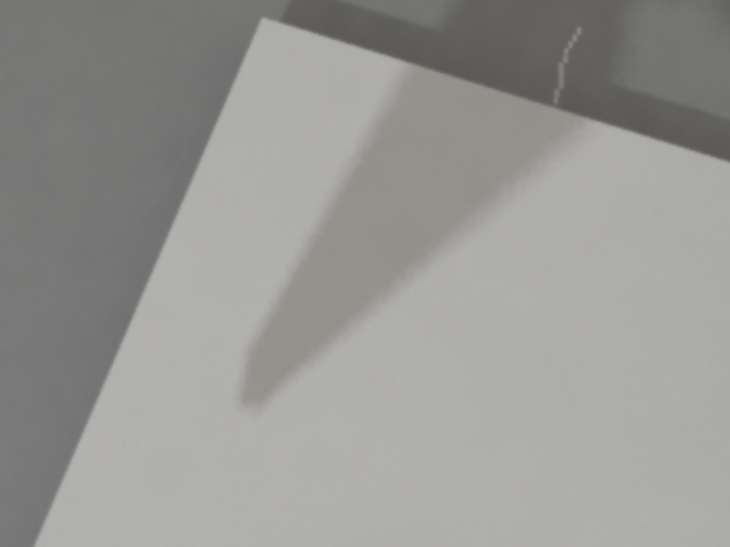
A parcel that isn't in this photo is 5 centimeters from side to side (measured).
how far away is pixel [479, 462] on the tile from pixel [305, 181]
4.6 centimeters

